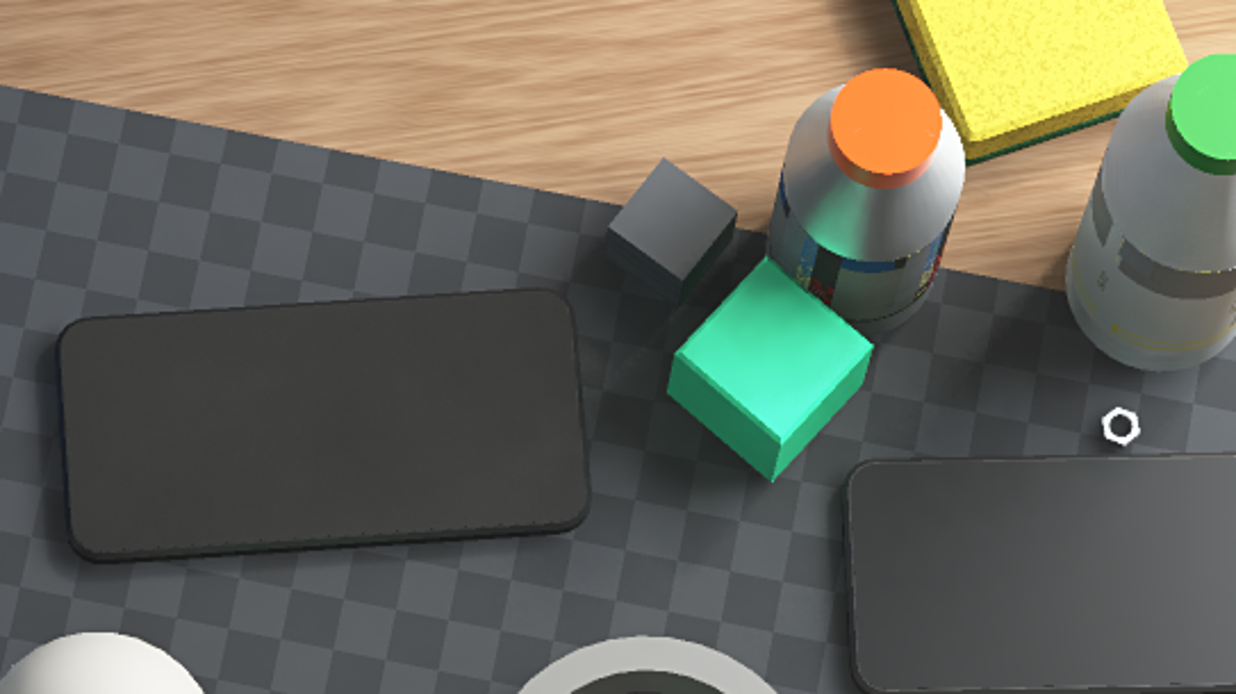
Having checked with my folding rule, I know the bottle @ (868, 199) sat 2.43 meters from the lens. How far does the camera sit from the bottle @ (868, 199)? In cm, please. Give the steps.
Depth = 243.0 cm (as stated)
No estimate is needed, so the answer is 243.0 cm.
